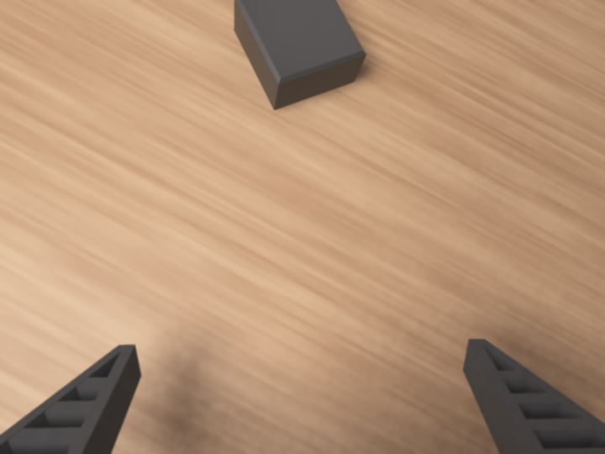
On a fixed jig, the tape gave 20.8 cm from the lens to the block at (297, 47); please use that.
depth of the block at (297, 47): 20.8 cm.
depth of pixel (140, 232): 20.1 cm.
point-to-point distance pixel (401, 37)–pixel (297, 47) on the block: 7.2 cm.
